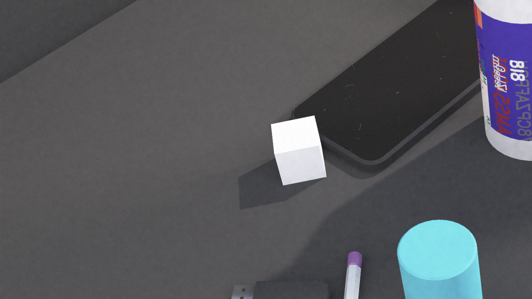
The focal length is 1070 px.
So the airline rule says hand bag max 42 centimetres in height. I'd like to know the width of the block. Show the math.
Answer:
Distance ≈ 58.7 cm
Endpoints: (275, 155), (321, 146)
Size in the image = √((321 - 275)² + (155 - 146)²) = 47 px
Real size = distance · size in the image / focal length = 58.7 · 47 / 1070 = 2.6 cm
